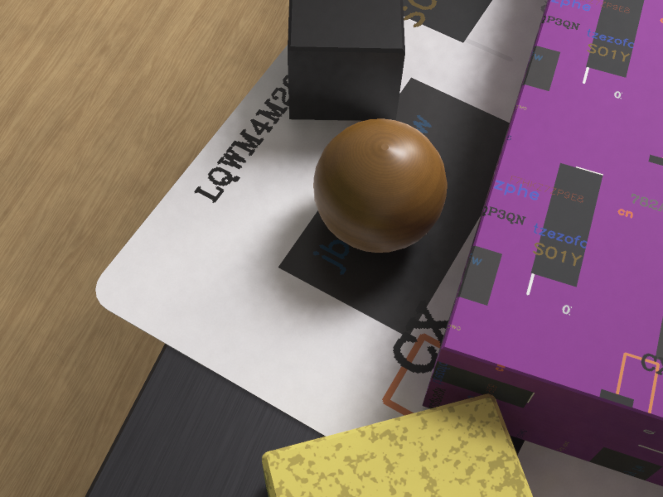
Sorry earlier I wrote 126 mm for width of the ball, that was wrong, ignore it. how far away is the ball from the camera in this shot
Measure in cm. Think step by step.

Real size ≈ 5.4 cm
Edges: (327, 225), (433, 146)
Apparent size = √((433 − 327)² + (225 − 146)²) = 132 px
Focal length ≈ 890 px
Distance from the camera = focal length × real size ÷ apparent size = 890 × 5.4 ÷ 132 = 36.4 cm
